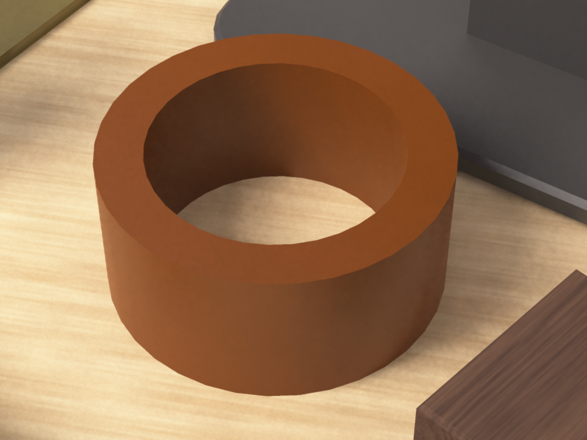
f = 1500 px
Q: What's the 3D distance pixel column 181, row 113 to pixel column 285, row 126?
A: approx 3.8 centimeters
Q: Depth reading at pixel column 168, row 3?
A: Looks like 55.7 centimeters.
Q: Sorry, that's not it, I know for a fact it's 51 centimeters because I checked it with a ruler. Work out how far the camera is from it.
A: Depth: 51 centimeters.
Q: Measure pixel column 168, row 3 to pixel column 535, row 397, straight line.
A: I get 23.8 centimeters.
